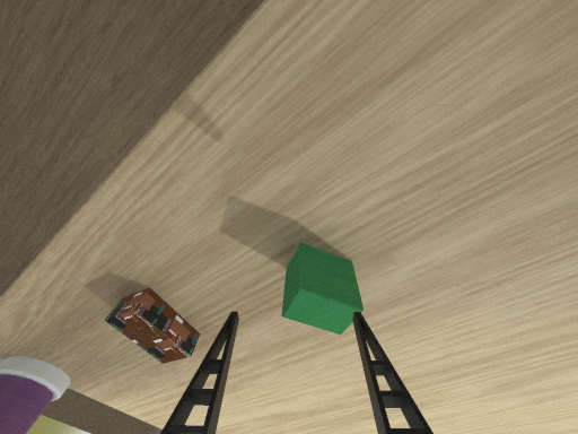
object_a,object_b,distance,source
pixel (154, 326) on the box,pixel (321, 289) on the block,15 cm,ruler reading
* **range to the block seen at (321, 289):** 14 cm
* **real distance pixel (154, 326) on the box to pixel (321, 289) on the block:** 15 cm
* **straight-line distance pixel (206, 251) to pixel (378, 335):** 17.3 cm
